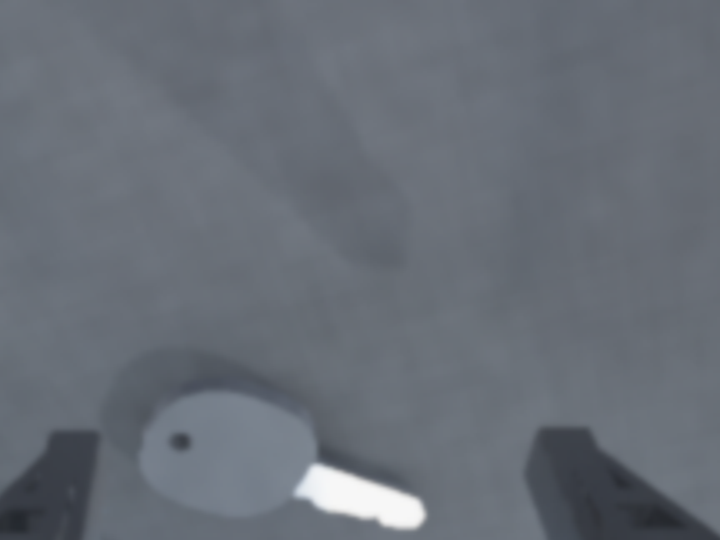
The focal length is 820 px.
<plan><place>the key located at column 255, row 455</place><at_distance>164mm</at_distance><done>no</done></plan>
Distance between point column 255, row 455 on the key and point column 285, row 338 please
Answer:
approximately 21mm
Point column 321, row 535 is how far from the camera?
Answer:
approximately 144mm
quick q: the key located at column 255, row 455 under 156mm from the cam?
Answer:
yes
